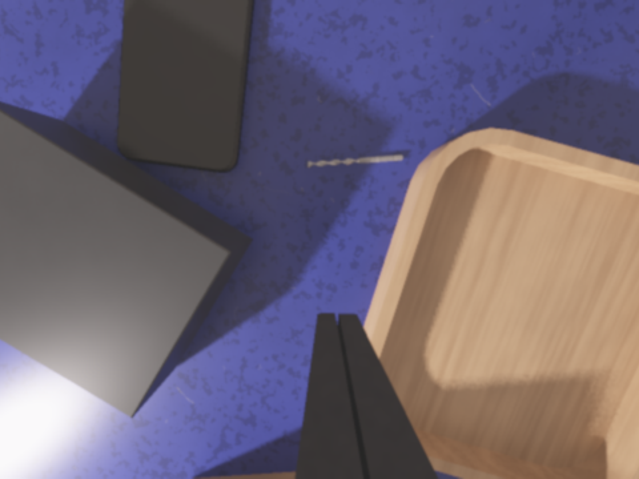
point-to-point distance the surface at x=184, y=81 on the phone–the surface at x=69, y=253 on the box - 0.11 m.
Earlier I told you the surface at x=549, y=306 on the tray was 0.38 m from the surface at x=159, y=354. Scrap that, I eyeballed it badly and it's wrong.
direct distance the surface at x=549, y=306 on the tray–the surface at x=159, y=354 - 0.224 m.
